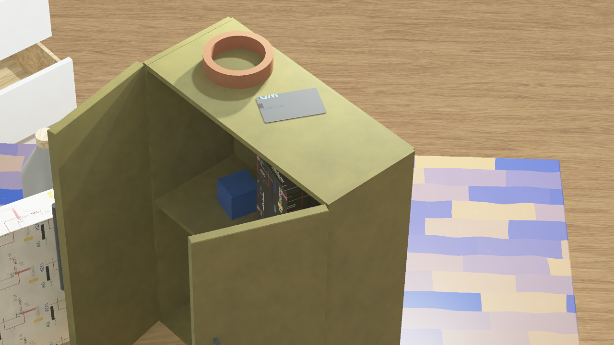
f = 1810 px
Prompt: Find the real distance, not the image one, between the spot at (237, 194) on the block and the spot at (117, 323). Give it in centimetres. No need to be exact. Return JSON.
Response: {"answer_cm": 30}

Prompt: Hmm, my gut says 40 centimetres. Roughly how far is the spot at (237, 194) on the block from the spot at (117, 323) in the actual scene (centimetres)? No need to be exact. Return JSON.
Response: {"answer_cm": 30}

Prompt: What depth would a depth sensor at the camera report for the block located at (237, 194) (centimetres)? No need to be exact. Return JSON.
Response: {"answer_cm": 263}

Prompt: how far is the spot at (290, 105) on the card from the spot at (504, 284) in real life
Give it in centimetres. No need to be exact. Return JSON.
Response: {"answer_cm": 66}

